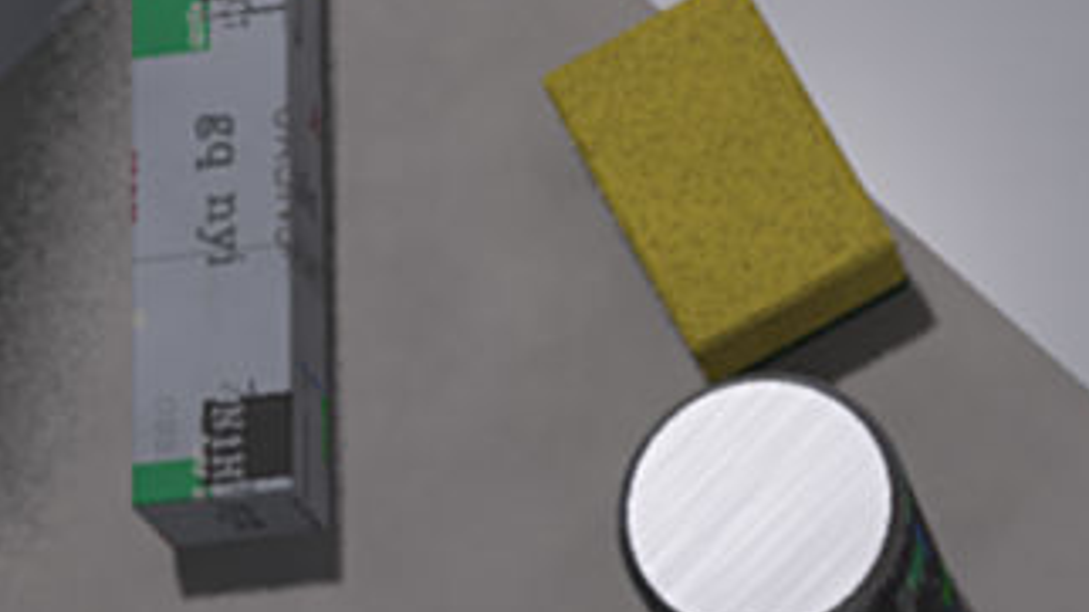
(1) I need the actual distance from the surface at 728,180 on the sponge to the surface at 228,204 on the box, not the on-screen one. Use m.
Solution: Estimated: 0.142m.
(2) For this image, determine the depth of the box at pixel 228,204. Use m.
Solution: 1.164m from the camera.
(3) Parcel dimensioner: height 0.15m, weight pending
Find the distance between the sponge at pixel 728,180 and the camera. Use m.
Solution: Approximately 1.153m.
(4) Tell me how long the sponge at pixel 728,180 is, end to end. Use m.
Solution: I make the sponge at pixel 728,180 about 0.102m.
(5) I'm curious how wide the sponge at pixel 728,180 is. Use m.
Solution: Roughly 0.064m.
